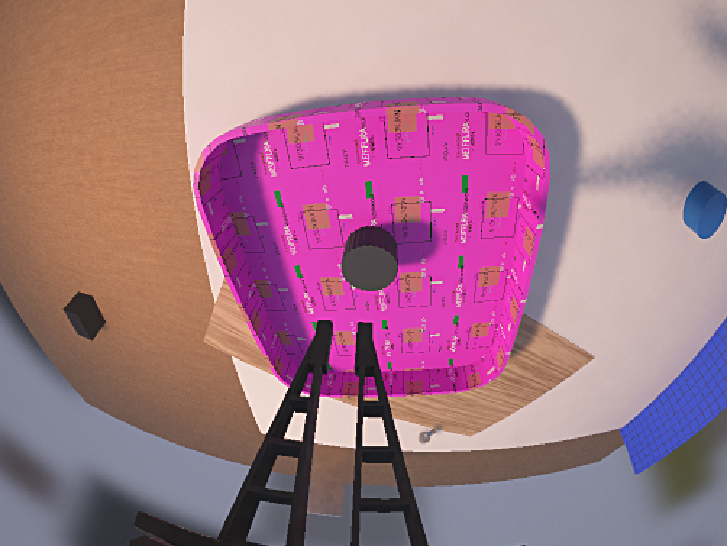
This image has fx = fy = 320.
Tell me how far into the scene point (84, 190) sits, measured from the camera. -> 126.3 cm.
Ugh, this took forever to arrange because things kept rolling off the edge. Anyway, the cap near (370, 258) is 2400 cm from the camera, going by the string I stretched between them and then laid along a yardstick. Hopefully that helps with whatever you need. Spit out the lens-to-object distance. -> It looks closer to 20.8 cm, so I'd double-check that 2400 cm.
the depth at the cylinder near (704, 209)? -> 15.9 cm.
